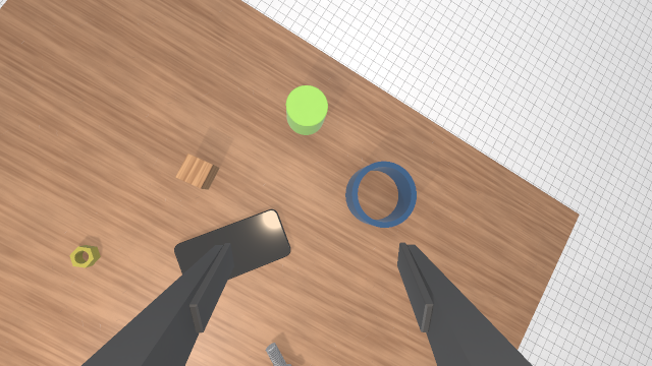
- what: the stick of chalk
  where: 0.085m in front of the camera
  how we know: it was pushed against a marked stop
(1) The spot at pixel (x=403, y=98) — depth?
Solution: 1.144m
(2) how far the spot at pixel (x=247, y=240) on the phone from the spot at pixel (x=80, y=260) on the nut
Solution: 0.216m
